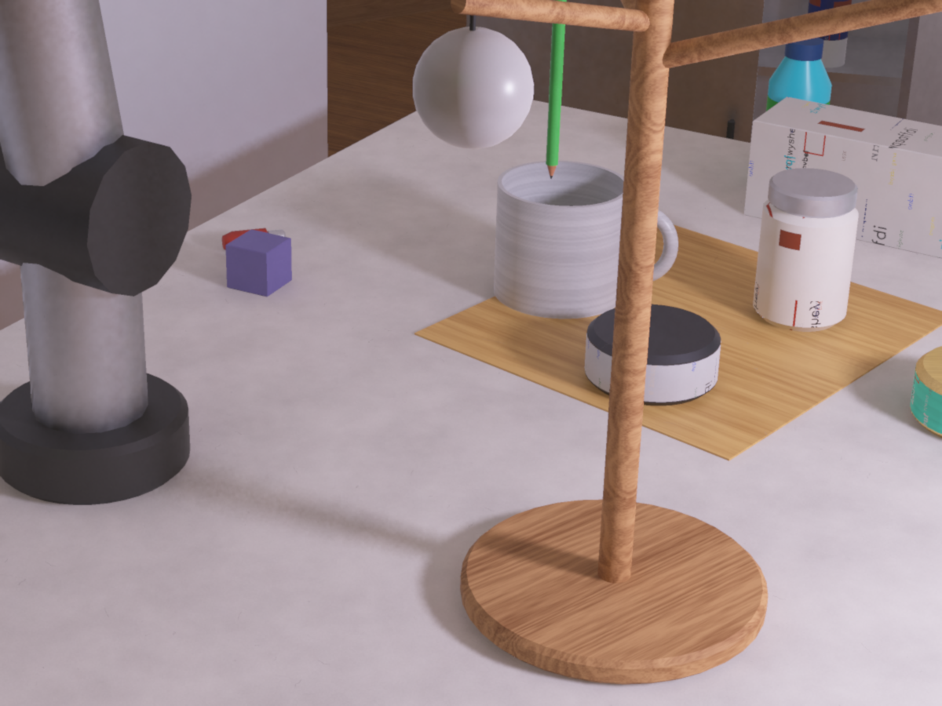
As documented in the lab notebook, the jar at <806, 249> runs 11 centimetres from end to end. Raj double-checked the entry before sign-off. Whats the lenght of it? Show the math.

Physical size ~ 11.0 cm (given)
Answer: 11.0 cm
